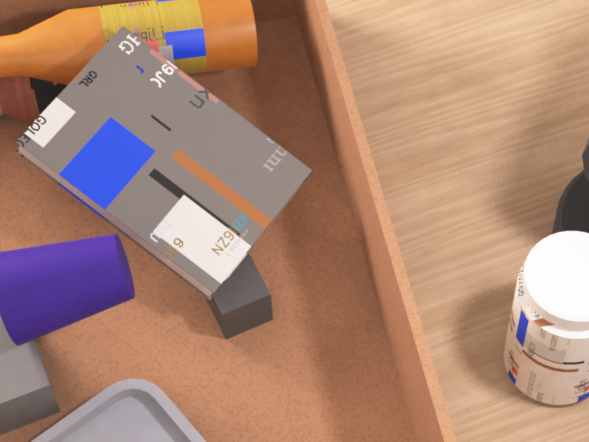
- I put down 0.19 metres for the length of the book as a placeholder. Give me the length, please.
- About 0.177 metres
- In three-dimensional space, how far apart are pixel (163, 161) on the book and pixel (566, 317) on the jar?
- About 0.314 metres
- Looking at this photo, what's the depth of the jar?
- About 0.936 metres
